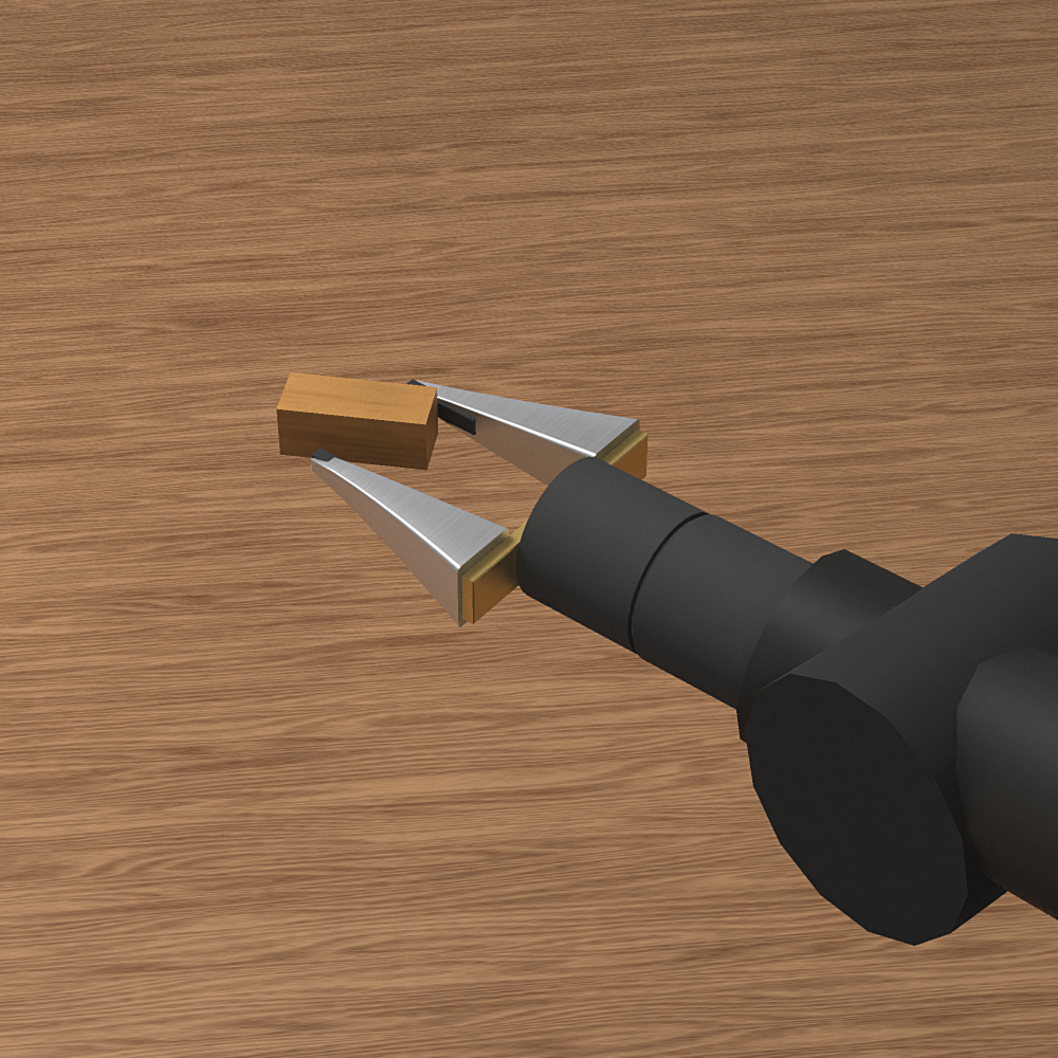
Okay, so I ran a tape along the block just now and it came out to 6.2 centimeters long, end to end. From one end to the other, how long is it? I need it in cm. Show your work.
Physical size = 6.2 cm (your figure)
Answer: 6.2 cm
